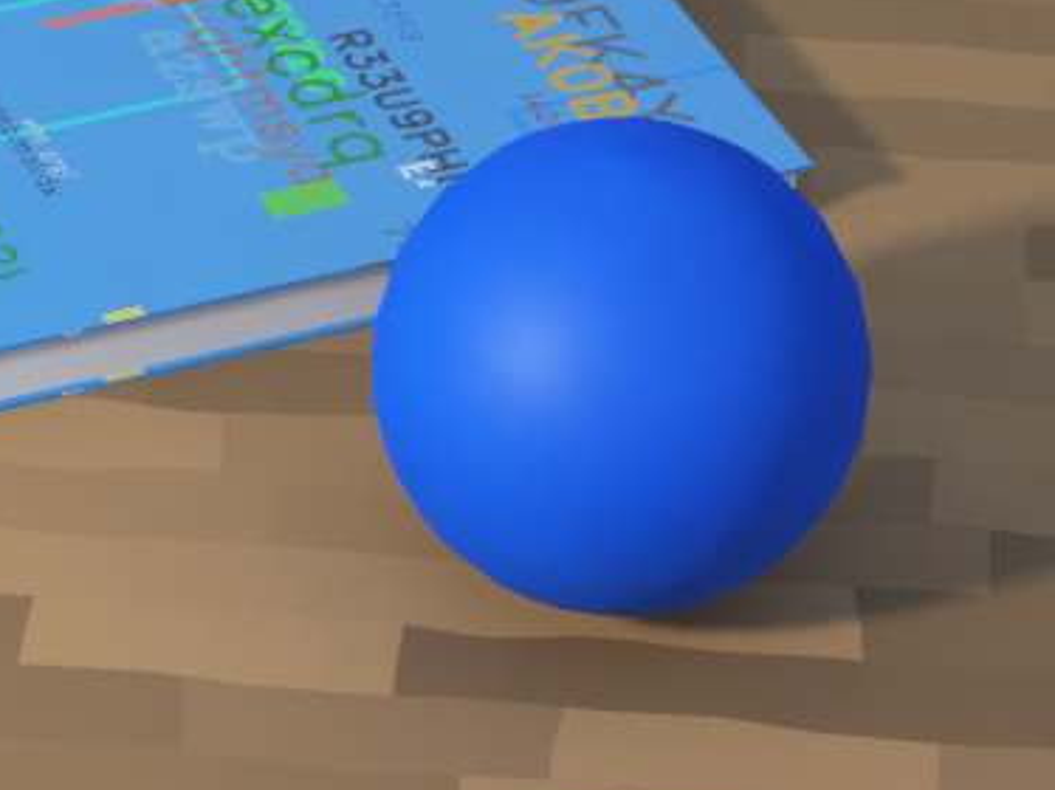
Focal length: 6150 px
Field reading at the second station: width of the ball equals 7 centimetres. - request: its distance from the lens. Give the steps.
Actual size = 7.0 cm (given)
Endpoints: (373, 365), (870, 365)
Apparent size = 870 - 373 = 497 px
Depth = focal length * actual size / apparent size = 6150 * 7.0 / 497 = 86.6 cm
